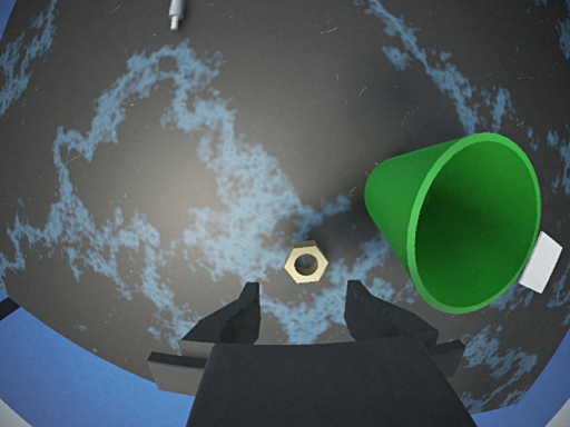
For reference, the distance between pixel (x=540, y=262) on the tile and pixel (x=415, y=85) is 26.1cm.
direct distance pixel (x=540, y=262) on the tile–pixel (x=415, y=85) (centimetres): 26.1
